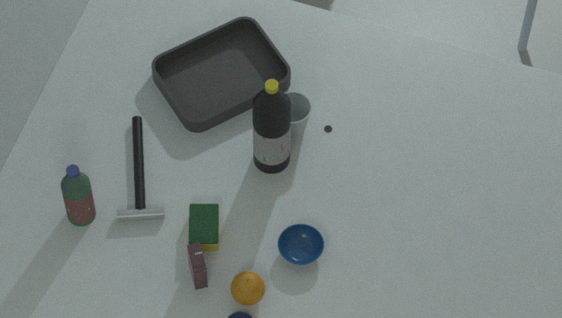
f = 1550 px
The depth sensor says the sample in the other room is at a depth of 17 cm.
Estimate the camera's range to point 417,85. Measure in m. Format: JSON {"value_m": 3.82}
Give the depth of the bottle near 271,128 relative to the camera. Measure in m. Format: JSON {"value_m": 3.52}
